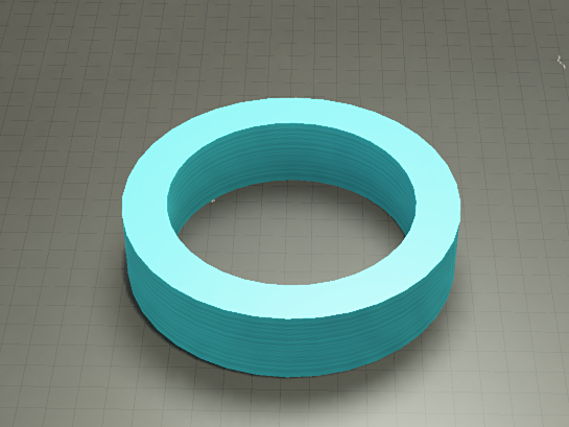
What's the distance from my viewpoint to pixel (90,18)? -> Around 57.2cm.
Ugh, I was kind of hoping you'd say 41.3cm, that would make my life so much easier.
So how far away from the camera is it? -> Around 57.2cm.
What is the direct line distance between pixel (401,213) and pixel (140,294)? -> Around 8.9cm.
